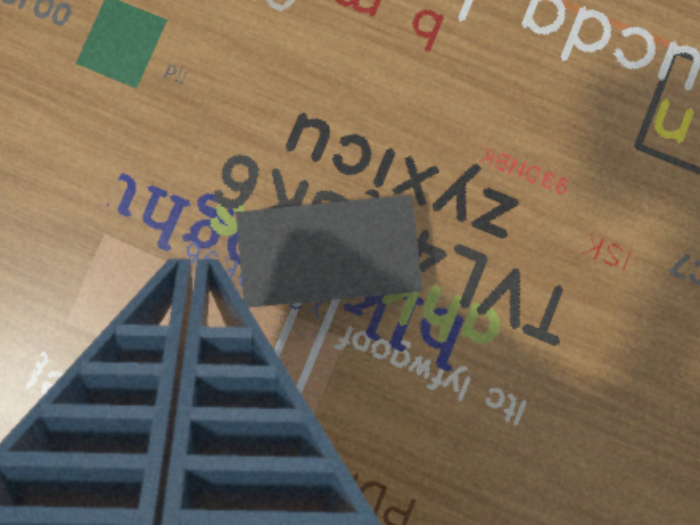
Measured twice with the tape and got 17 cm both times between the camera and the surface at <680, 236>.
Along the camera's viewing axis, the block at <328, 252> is 15.5 cm out.
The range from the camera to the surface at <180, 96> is 16.6 cm.
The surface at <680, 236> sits 17 cm from the camera.
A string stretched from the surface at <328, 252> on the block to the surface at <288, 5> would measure 5.5 cm.
